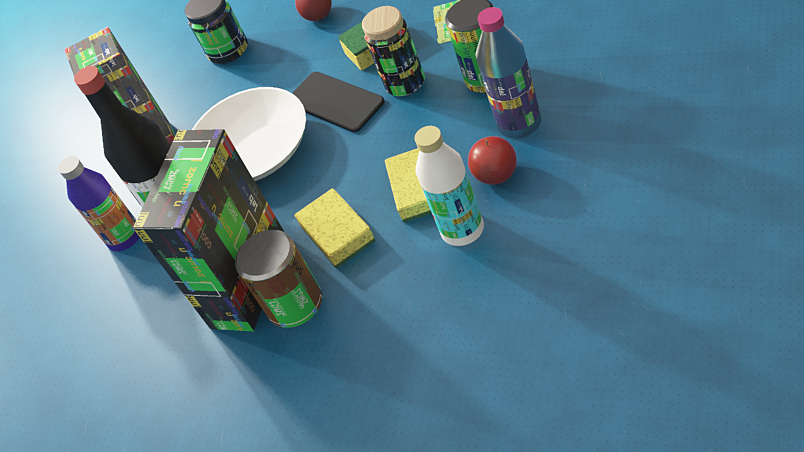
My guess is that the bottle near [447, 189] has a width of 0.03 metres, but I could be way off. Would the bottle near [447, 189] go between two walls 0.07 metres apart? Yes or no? Yes.
